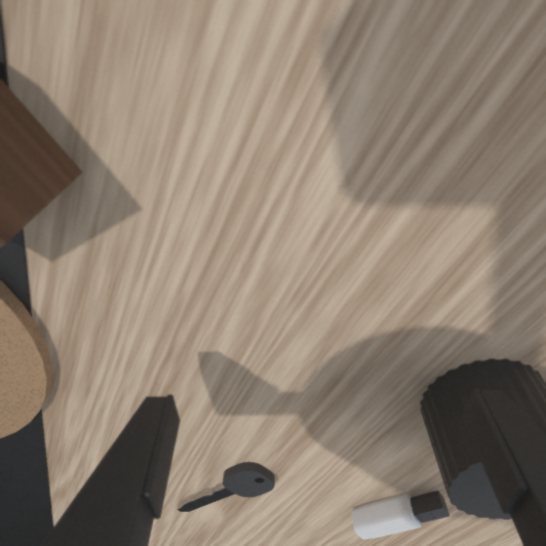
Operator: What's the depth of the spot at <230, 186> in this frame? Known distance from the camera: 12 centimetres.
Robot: 12 centimetres
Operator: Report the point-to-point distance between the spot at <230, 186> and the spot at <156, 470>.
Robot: approximately 8.4 centimetres
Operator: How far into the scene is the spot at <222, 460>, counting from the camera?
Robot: approximately 20.7 centimetres
